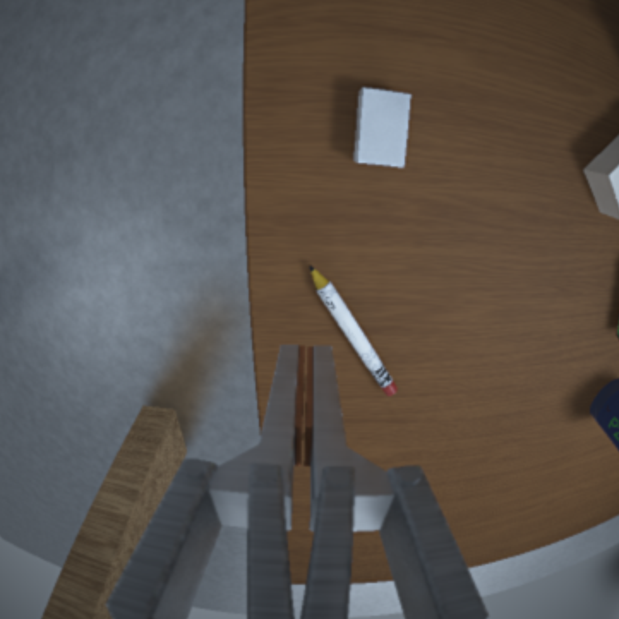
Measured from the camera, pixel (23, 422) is 1501mm away.
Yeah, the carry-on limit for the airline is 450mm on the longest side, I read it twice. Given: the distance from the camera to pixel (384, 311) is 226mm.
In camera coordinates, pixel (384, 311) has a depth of 226mm.
